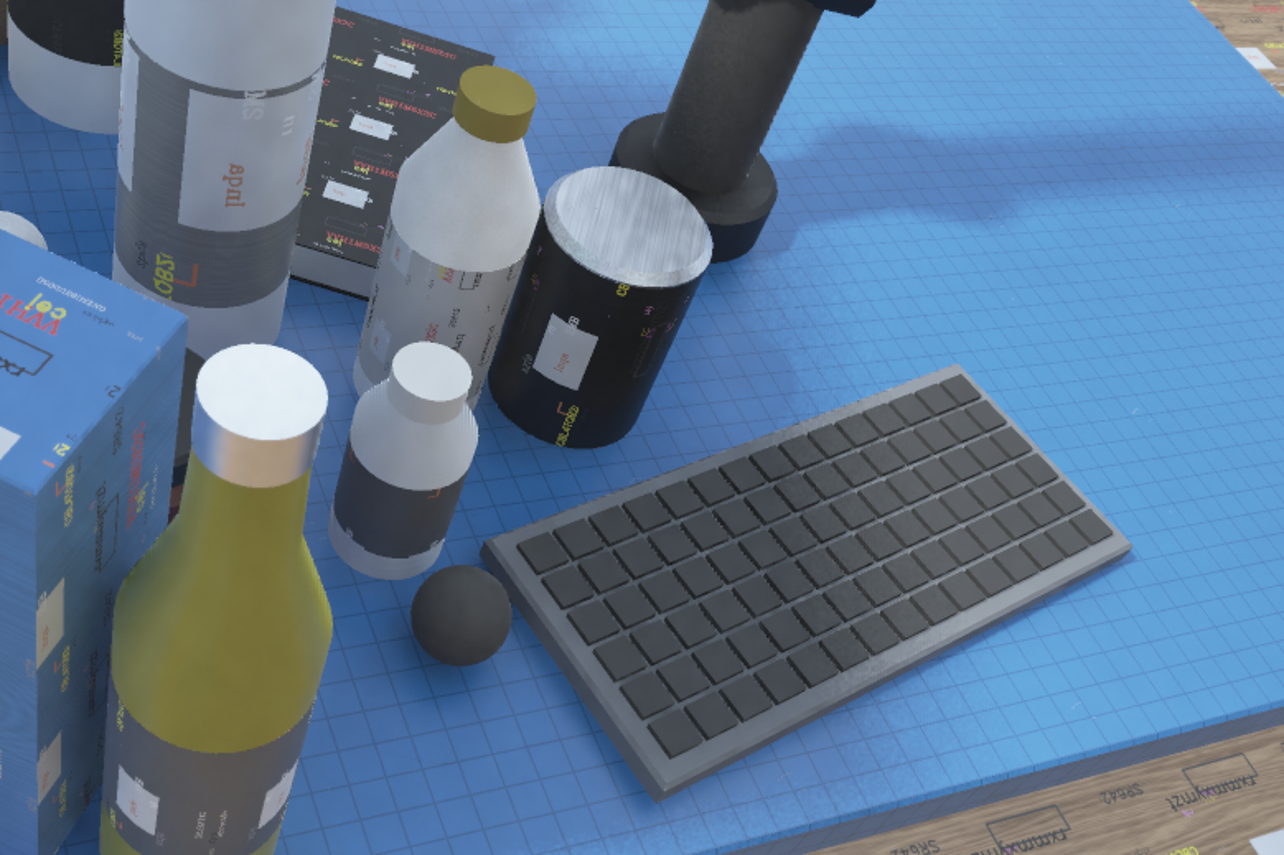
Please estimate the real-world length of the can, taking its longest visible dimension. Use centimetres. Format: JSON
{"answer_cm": 12.6}
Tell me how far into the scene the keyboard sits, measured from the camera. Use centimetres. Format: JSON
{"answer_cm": 63.8}
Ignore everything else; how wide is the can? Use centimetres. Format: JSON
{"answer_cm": 7}
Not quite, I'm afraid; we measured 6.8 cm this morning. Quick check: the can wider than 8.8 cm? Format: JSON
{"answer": false}
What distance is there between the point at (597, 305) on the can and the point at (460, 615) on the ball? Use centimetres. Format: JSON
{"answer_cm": 13.9}
